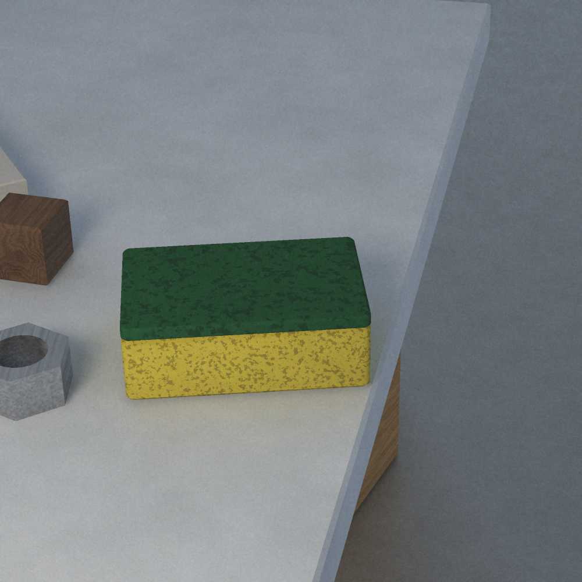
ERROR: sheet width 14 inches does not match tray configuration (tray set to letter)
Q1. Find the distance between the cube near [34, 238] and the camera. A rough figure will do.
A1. 27 inches

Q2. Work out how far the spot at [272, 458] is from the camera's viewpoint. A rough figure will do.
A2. 23 inches

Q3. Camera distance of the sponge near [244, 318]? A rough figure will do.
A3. 24 inches

